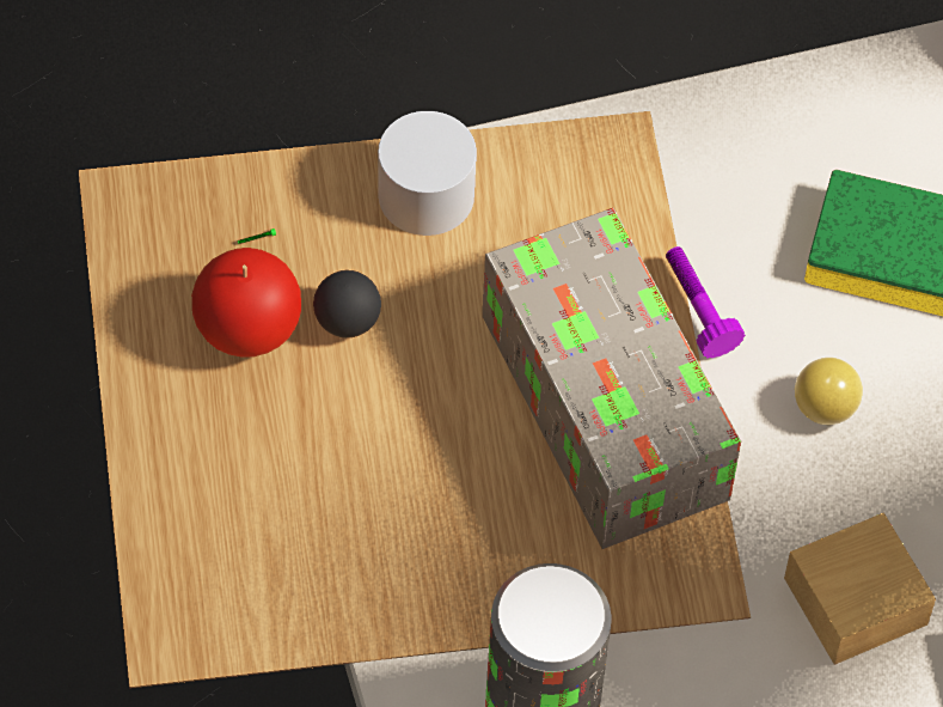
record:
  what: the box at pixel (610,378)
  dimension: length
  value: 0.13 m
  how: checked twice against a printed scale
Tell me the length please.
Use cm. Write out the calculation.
Physical span = 13.0 cm, as given
No estimate is needed, so the answer is 13.0 cm.
